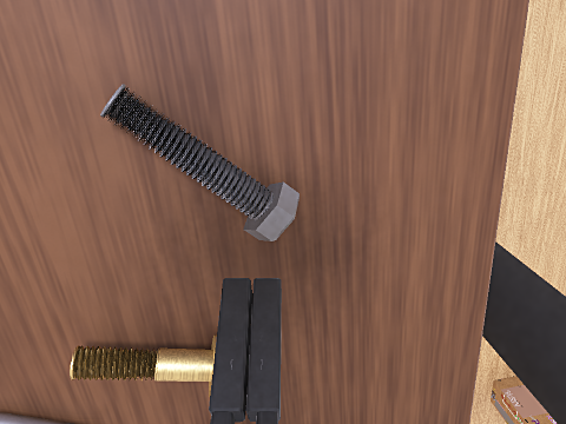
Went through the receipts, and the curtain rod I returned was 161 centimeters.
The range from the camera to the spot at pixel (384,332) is 19 centimeters.
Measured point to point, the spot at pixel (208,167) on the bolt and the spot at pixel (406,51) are 7 centimeters apart.
